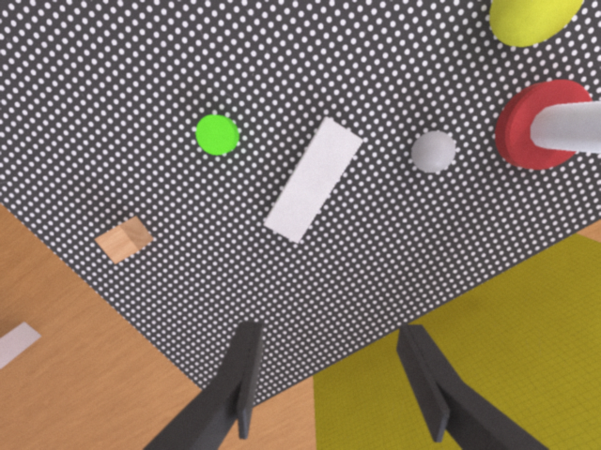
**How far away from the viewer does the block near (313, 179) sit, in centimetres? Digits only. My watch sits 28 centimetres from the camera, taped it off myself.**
31.5

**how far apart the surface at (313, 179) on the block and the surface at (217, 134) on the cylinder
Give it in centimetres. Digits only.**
11.1

